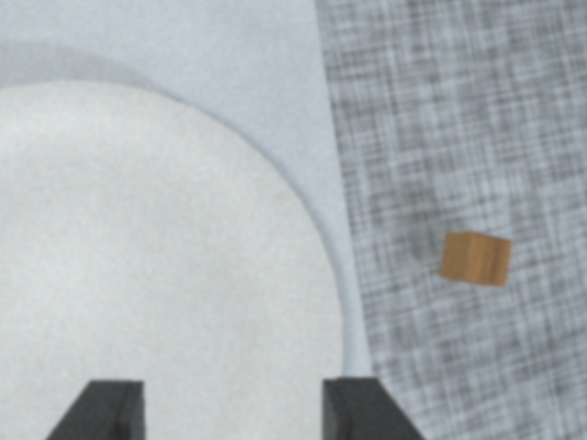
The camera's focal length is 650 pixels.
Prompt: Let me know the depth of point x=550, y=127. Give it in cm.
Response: The camera is 38.2 centimetres from point x=550, y=127.

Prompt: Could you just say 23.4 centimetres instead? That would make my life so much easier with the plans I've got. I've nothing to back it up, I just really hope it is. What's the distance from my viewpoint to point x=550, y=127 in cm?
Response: 38.2 centimetres or so.

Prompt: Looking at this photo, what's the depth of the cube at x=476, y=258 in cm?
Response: Looks like 33.3 centimetres.

